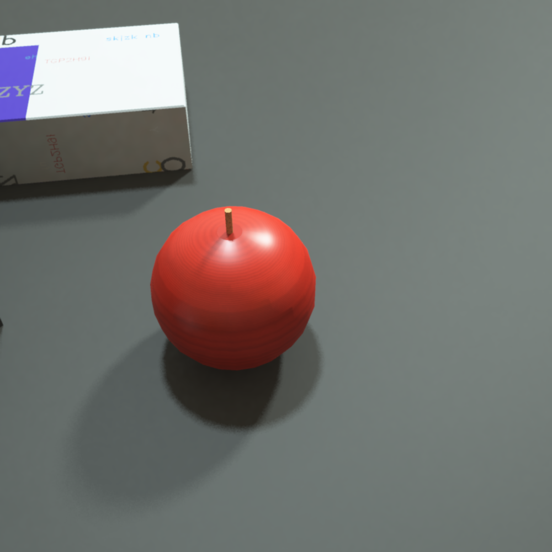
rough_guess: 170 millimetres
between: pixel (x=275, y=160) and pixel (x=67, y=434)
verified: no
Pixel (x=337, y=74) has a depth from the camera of 451 millimetres.
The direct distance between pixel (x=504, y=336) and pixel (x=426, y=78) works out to 205 millimetres.
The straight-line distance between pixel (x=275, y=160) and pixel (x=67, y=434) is 186 millimetres.
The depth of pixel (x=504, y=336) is 304 millimetres.
